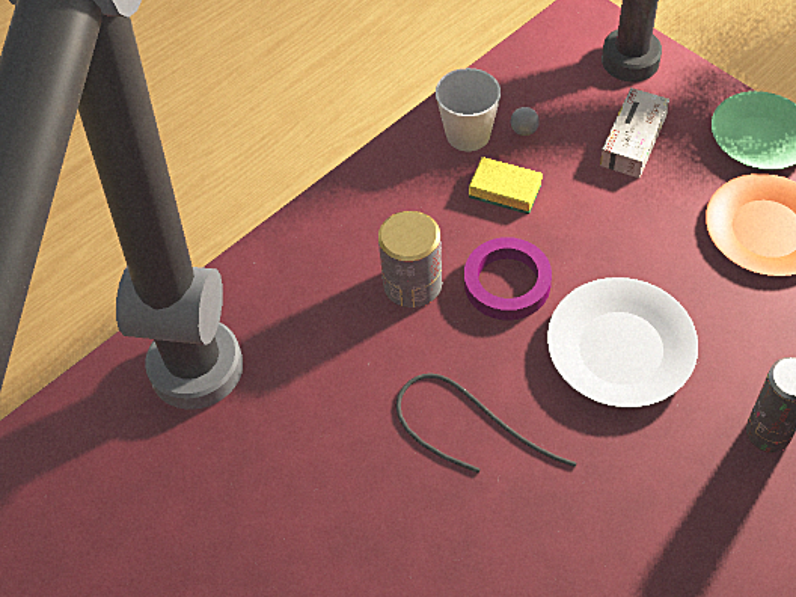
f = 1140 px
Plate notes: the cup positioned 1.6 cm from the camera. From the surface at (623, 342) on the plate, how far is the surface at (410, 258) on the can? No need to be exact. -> 0.3 m
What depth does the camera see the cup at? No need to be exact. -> That 1.6 cm doesn't fit this picture. I'd estimate 1.6 m.
